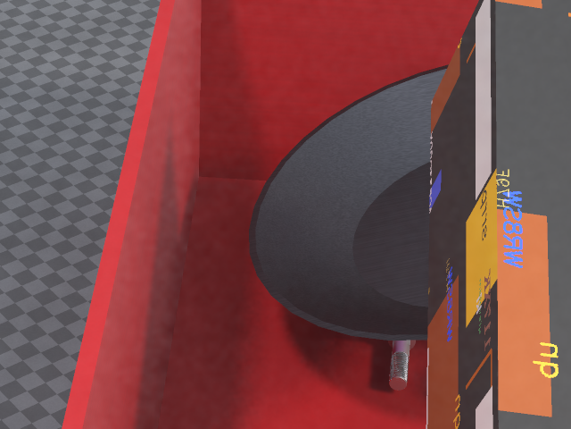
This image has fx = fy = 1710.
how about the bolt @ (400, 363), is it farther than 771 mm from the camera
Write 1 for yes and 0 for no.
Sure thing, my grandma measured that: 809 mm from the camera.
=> 1
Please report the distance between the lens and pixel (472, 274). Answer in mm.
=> 621 mm
